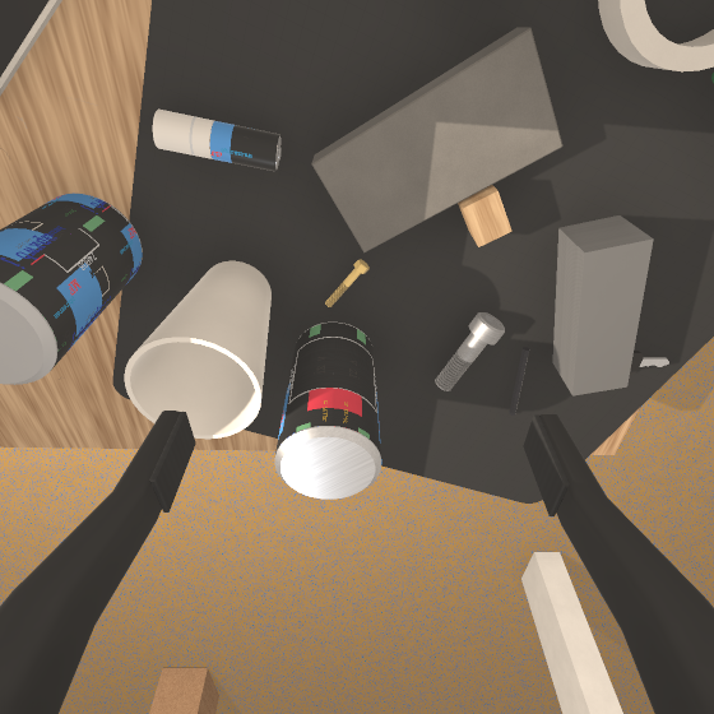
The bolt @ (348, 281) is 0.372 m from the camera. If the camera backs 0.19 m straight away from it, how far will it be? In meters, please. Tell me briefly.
It works out to 0.562 m.
